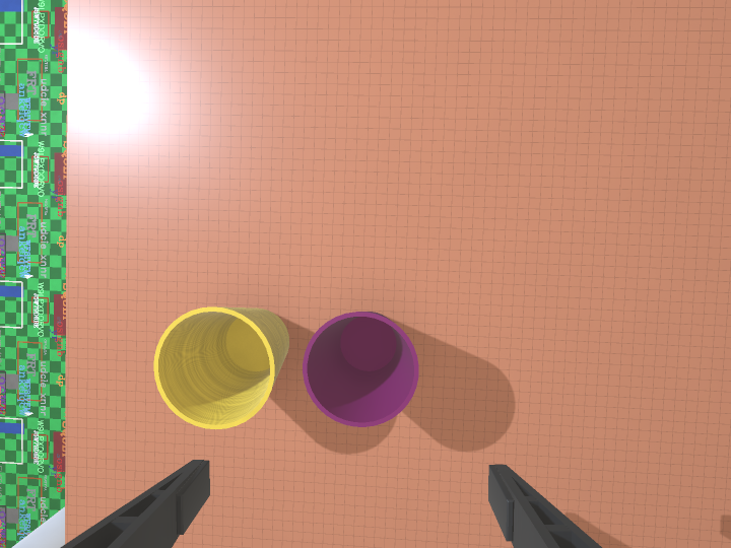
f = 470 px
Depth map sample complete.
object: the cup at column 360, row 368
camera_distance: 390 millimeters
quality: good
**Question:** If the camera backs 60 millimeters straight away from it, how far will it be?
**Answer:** 450 millimeters

